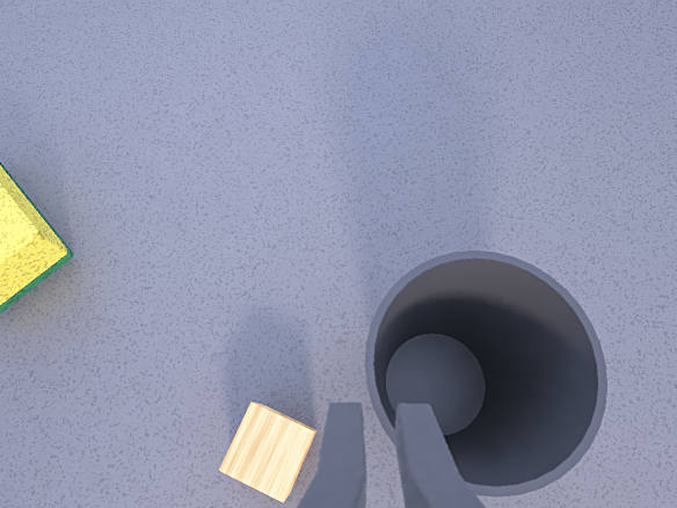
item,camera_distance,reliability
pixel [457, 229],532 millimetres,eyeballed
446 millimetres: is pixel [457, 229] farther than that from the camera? nope
